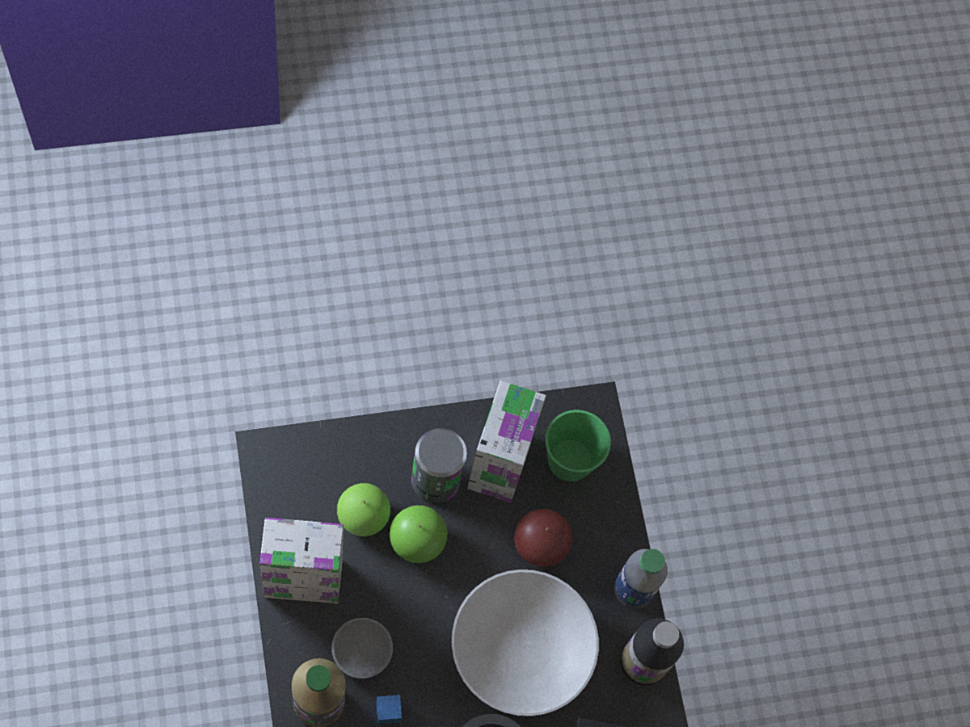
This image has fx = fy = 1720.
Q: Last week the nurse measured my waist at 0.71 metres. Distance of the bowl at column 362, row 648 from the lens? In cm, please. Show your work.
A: Physical span ≈ 7.8 cm
Opposite edges: (331, 648), (392, 648)
Apparent span = 392 − 331 = 61 px
Distance = focal length × physical span / apparent span = 1720 × 7.8 / 61 = 219.9 cm
